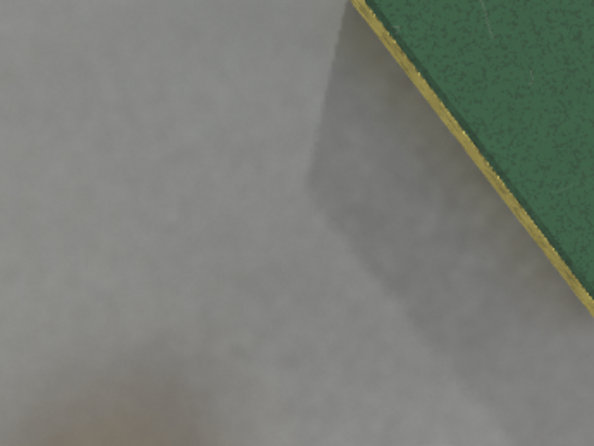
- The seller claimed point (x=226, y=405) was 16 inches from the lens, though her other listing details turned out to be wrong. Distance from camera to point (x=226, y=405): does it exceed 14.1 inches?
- No
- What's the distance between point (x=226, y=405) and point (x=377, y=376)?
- It's about 1.5 inches.
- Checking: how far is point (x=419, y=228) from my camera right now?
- Roughly 9.2 inches.
